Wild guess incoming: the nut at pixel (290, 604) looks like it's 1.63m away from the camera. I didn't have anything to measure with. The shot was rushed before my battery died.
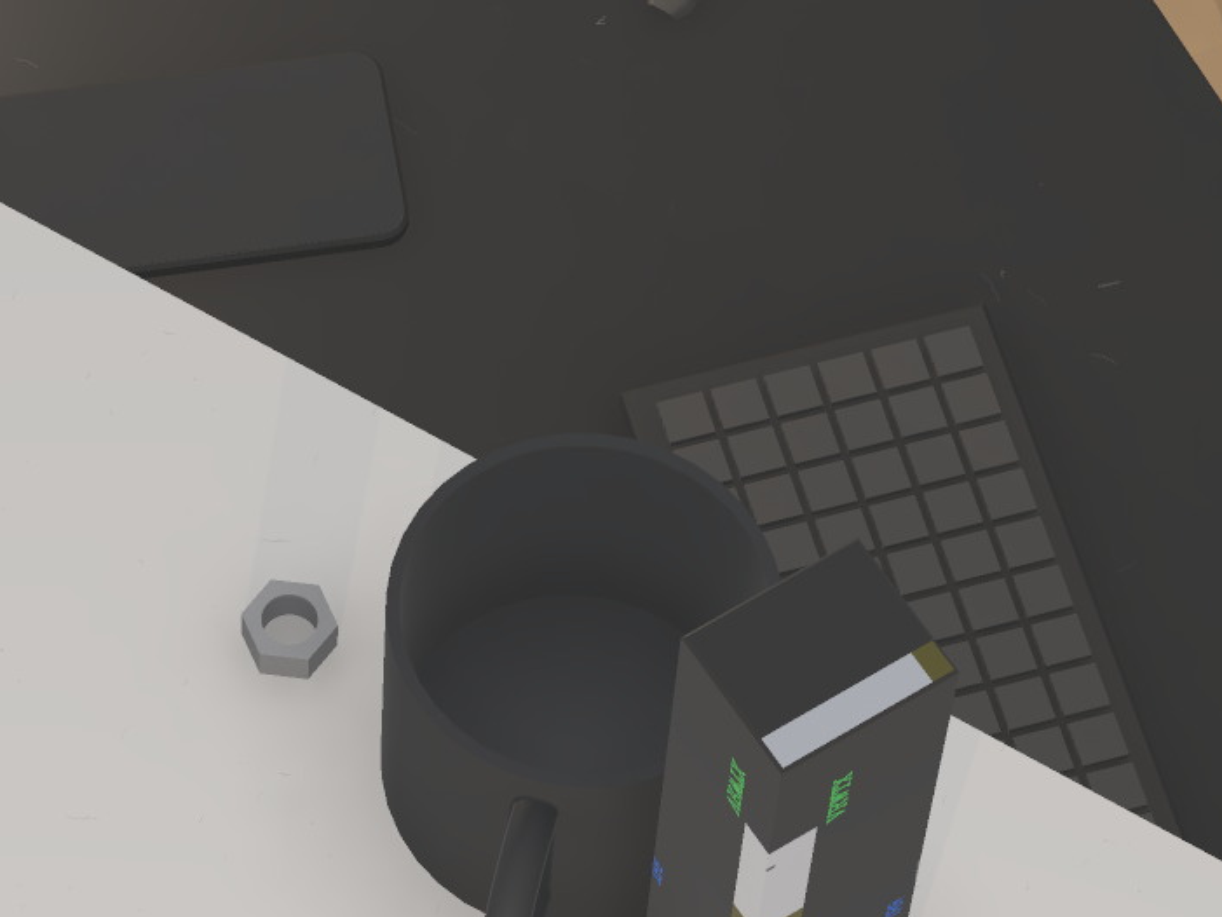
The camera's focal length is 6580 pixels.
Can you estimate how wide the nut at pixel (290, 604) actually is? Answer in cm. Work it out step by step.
Distance ~ 149.5 cm
Edges: (242, 623), (337, 634)
Span in the image = sqrt((337 - 242)**2 + (634 - 623)**2) = 96 px
Physical span = distance * span in the image / focal length = 149.5 * 96 / 6580 = 2.2 cm
